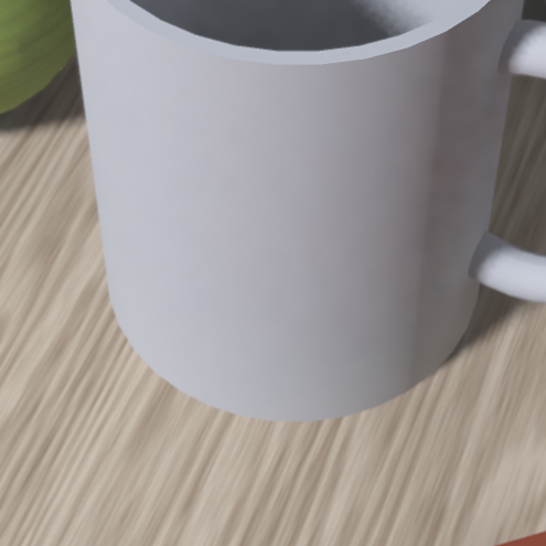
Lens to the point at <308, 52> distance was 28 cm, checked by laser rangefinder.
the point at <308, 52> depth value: 28 cm
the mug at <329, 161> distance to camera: 29.9 cm
